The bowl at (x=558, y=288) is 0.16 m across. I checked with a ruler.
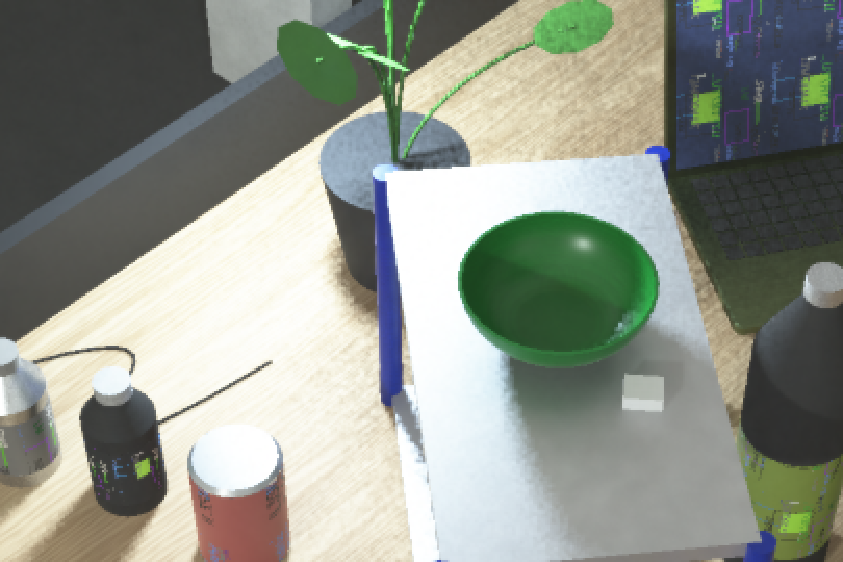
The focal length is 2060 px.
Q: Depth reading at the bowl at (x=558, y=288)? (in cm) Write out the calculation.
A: Real size = 16.0 cm (from the question)
Endpoints: (458, 289), (658, 289)
Size in the image = 658 - 458 = 200 px
Depth = focal length * real size / size in the image = 2060 * 16.0 / 200 = 164.8 cm
